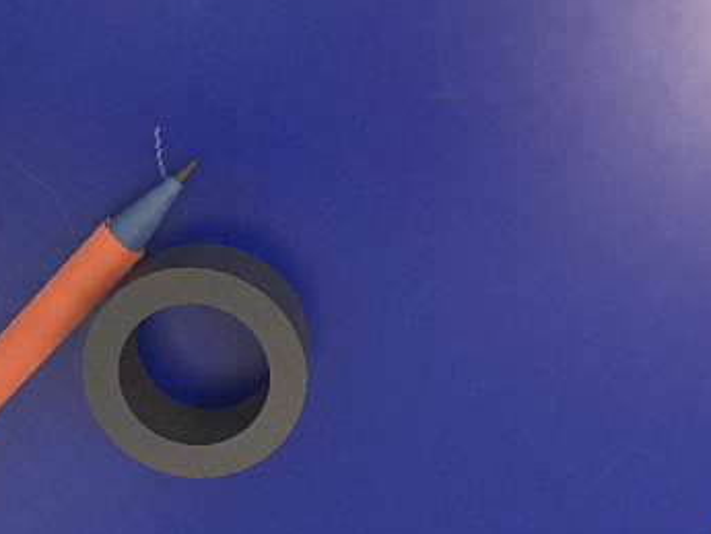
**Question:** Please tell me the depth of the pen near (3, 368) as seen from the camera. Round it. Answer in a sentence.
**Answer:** The camera sees the pen near (3, 368) at a depth of 0.23 metres.

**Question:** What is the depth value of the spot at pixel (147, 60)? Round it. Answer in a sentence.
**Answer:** The distance from the camera to the spot at pixel (147, 60) is 0.22 metres.

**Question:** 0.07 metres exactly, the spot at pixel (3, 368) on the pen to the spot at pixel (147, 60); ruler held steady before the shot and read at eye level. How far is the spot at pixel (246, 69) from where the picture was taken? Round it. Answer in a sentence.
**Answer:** The depth of the spot at pixel (246, 69) is 0.21 metres.

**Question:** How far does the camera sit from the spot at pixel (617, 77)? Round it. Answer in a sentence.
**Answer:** The depth of the spot at pixel (617, 77) is 0.21 metres.

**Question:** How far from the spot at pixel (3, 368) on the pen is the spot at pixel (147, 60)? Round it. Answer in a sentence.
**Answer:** The 3D distance between the spot at pixel (3, 368) on the pen and the spot at pixel (147, 60) comes to 0.07 metres.

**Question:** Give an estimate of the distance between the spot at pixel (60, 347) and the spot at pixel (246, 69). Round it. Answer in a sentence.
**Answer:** The spot at pixel (60, 347) and the spot at pixel (246, 69) are 0.07 metres apart.

